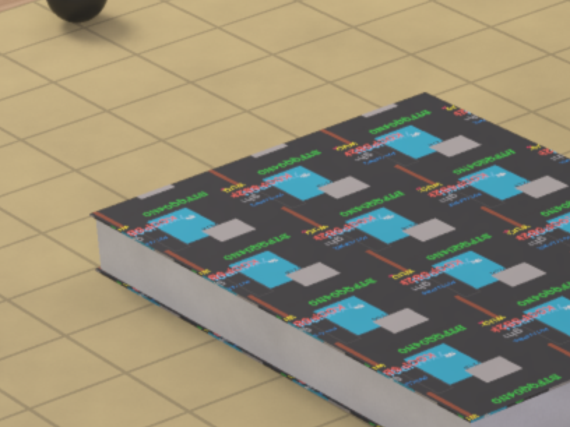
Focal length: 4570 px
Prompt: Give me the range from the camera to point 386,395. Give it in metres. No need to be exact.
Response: 1.7

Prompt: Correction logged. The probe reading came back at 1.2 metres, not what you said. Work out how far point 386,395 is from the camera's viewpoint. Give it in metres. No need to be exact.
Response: 1.2

